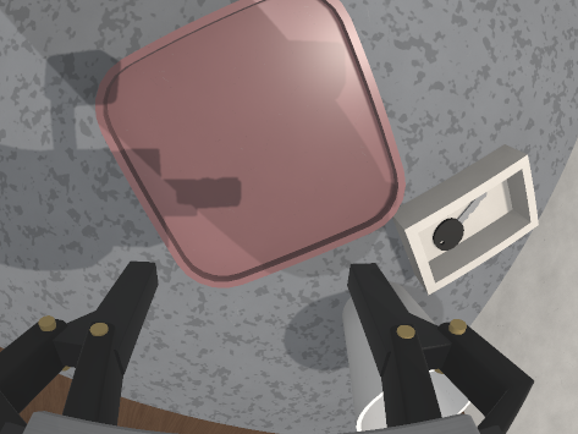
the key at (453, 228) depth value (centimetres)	27.4
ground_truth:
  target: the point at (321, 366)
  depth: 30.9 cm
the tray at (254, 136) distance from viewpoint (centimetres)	21.4
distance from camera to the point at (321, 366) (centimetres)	30.9
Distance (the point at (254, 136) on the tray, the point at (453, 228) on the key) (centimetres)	16
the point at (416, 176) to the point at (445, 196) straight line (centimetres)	2.5
